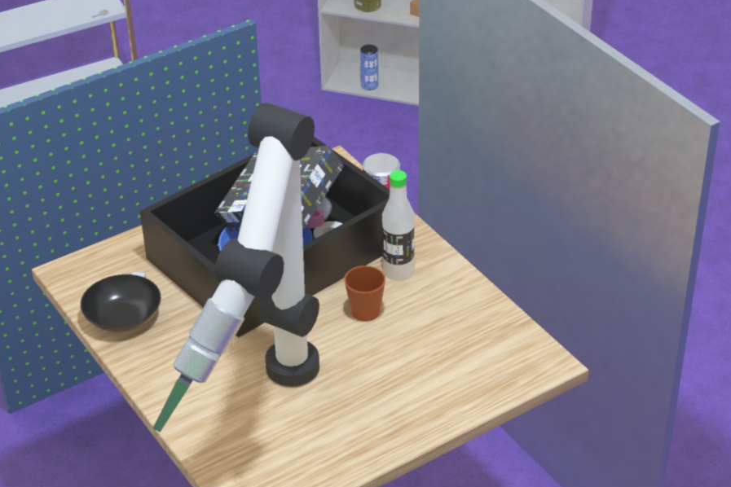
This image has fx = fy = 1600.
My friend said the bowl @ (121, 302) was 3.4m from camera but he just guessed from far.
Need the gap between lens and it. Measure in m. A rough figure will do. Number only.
3
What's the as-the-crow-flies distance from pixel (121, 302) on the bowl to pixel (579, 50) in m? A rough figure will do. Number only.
1
